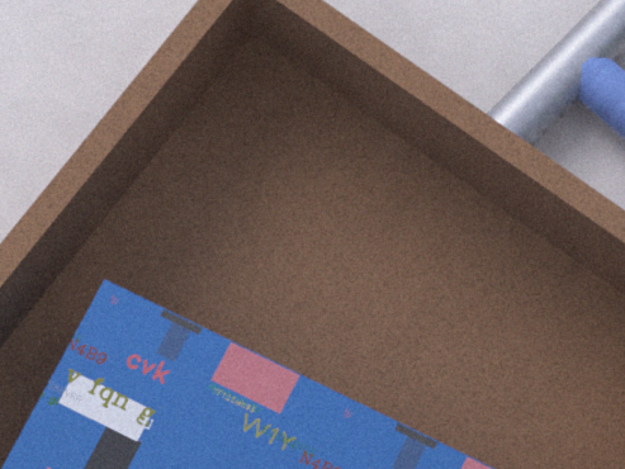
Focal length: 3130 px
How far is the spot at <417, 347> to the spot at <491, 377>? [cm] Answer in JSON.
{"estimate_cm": 4}
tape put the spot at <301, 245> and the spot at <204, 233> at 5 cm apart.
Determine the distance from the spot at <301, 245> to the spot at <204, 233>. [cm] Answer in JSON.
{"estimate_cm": 5}
